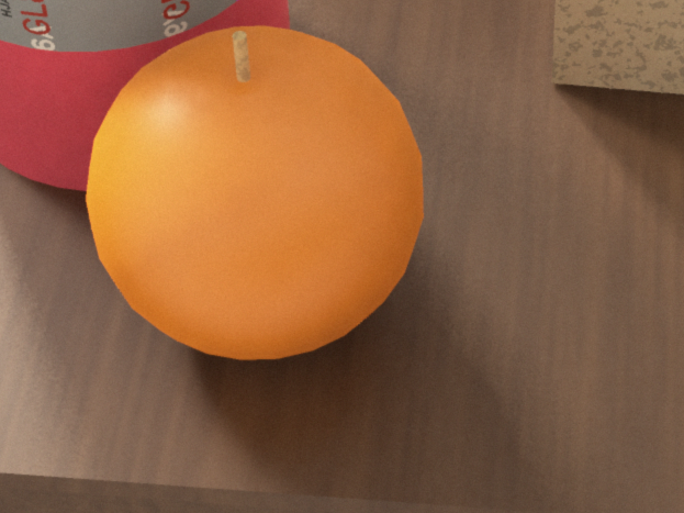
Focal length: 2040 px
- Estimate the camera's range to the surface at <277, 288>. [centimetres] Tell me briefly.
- That's 36.3 cm.
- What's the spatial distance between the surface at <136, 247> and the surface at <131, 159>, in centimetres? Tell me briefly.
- About 1.6 cm.
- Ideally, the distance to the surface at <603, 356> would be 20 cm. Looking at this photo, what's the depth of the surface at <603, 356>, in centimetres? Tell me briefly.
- Depth: 39.7 cm.
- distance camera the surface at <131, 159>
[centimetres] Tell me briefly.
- 36.7 cm.
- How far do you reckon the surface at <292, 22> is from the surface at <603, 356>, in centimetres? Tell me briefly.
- Straight line: 11.9 cm.
